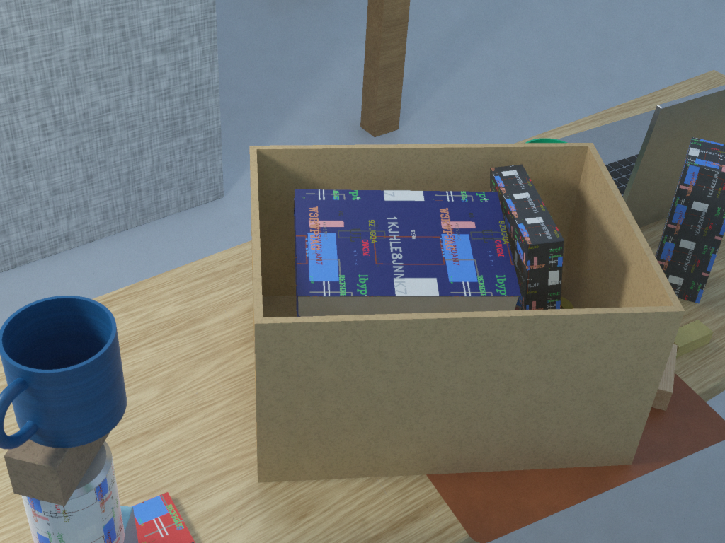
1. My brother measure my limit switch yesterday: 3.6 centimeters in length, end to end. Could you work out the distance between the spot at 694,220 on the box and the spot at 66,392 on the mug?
approx. 81.5 centimeters
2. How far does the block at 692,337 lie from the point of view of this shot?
approx. 118.3 centimeters
